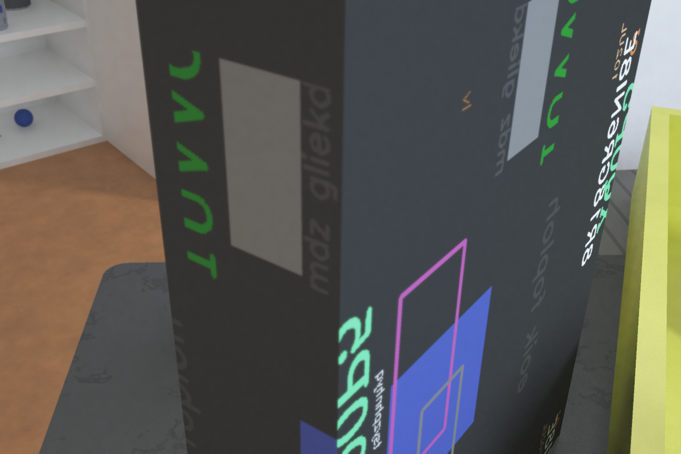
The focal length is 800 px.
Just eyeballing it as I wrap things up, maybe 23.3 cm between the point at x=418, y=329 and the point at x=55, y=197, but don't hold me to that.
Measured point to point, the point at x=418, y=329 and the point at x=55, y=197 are 180.9 cm apart.
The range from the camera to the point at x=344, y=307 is 17.2 cm.
